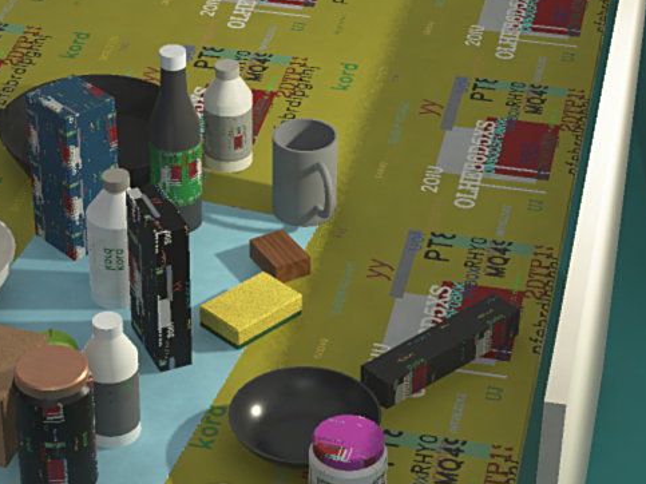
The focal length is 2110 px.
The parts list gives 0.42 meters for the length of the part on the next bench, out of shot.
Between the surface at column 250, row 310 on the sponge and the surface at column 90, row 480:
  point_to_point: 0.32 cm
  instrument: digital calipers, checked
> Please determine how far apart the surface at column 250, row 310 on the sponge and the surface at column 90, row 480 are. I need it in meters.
0.32 cm can't be right. It looks like about 0.32 meters.
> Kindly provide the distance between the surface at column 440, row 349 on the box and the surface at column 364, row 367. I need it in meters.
~0.09 meters
